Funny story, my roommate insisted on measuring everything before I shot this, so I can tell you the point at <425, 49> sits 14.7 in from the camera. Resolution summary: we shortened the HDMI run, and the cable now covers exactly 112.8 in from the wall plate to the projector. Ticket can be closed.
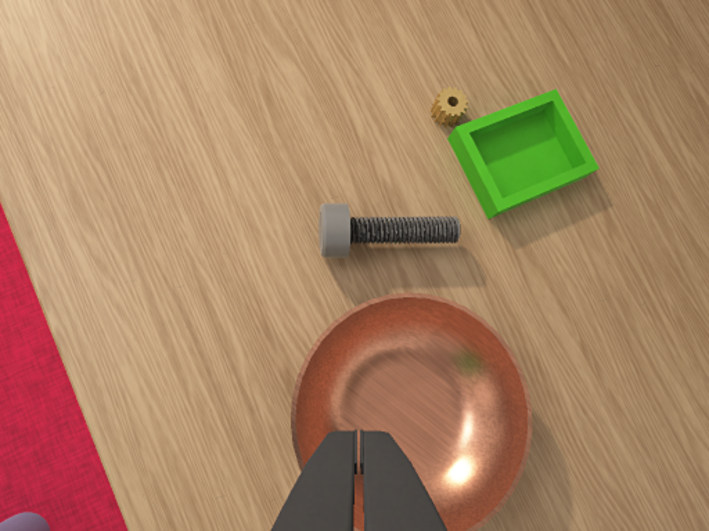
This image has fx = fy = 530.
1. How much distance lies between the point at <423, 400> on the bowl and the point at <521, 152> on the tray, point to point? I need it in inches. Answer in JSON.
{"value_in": 7.1}
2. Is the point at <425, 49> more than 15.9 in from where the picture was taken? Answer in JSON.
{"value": false}
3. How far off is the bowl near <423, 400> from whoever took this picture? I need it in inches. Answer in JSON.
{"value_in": 12.6}
